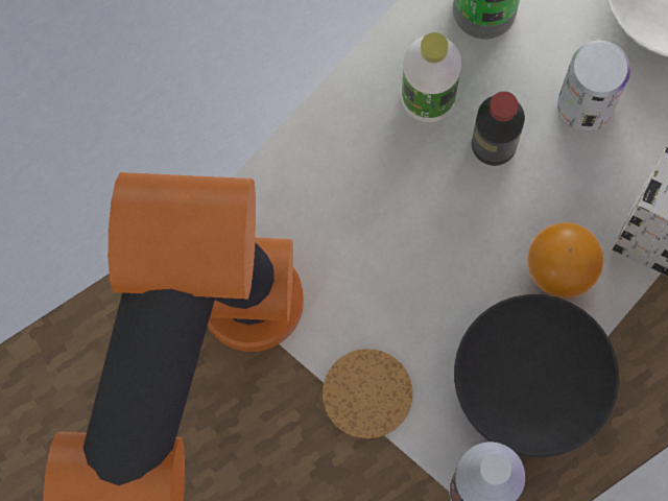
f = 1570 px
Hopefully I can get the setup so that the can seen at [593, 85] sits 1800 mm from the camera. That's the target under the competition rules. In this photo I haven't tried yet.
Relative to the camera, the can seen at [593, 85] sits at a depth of 1695 mm.
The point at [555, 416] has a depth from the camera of 1722 mm.
